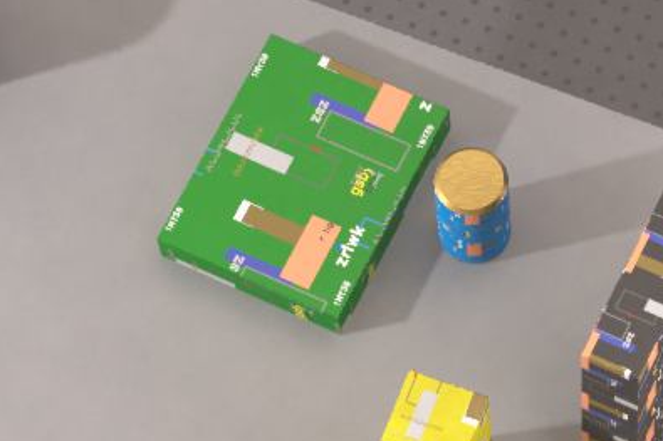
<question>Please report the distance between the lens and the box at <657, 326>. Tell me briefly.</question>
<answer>The depth of the box at <657, 326> is 306 cm.</answer>
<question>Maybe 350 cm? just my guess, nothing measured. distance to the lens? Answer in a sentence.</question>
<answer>Seen from the camera, the box at <657, 326> lies at a depth of 306 cm.</answer>
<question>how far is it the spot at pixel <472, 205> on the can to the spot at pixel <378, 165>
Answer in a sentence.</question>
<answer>The Euclidean distance from the spot at pixel <472, 205> on the can to the spot at pixel <378, 165> measures 14 cm.</answer>
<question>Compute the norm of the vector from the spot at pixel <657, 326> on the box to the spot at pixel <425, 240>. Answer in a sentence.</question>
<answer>The straight-line distance between the spot at pixel <657, 326> on the box and the spot at pixel <425, 240> is 41 cm.</answer>
